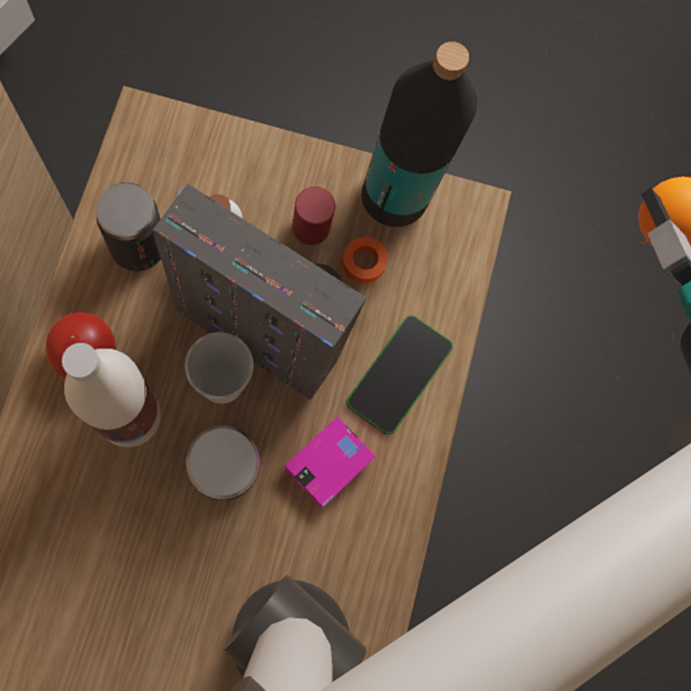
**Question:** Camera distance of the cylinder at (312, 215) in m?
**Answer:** roughly 0.985m

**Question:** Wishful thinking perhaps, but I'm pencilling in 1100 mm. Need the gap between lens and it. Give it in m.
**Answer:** roughly 0.985m

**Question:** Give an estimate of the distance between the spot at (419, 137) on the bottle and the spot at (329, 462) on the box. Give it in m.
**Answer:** roughly 0.375m

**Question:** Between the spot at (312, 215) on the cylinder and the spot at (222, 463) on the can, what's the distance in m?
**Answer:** roughly 0.31m

